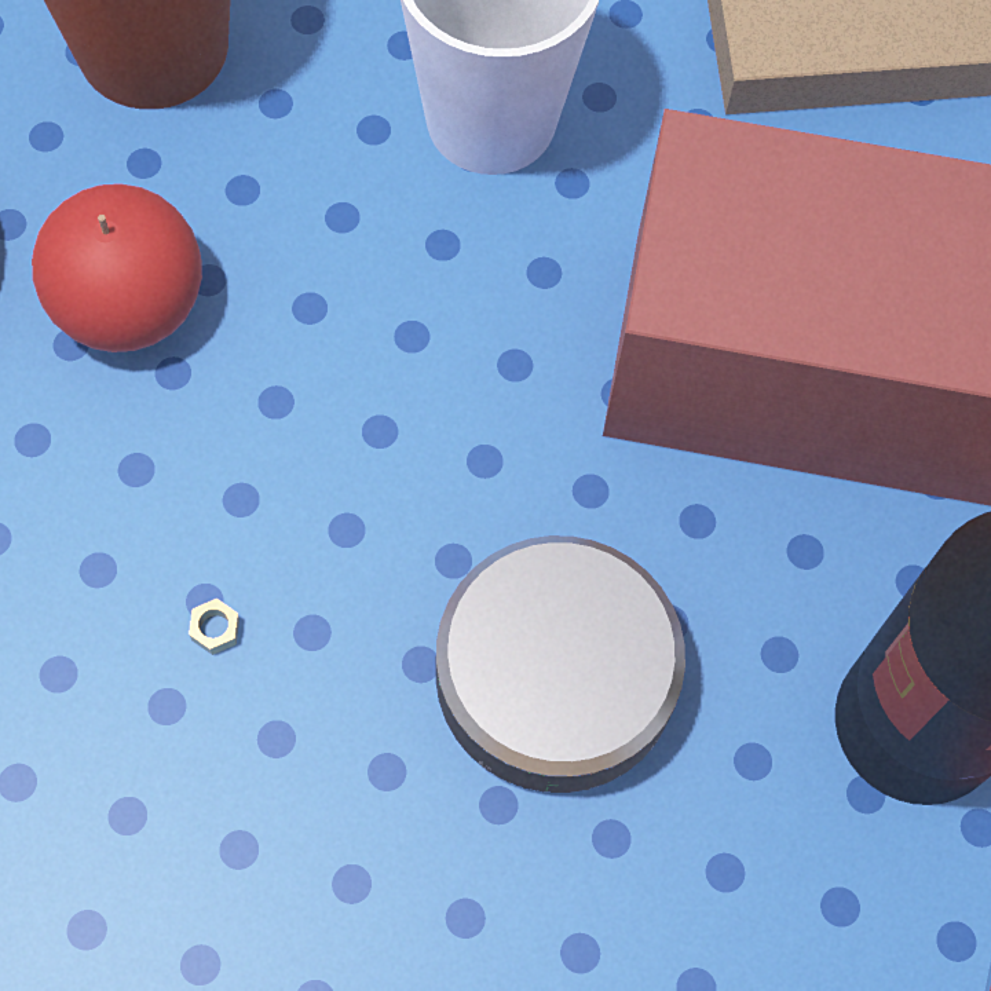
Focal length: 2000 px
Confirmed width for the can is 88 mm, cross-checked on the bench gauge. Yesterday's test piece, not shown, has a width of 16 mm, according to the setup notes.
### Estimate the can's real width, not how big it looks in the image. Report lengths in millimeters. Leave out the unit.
88

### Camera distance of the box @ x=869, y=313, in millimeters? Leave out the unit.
695

